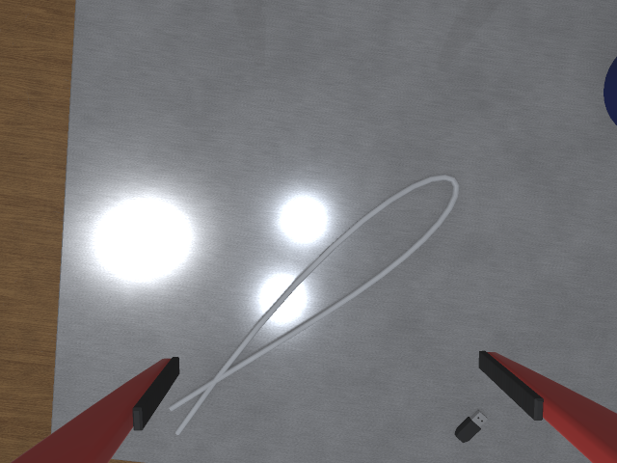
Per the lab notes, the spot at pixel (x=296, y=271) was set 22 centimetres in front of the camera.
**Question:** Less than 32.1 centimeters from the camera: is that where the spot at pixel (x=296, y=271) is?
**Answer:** yes

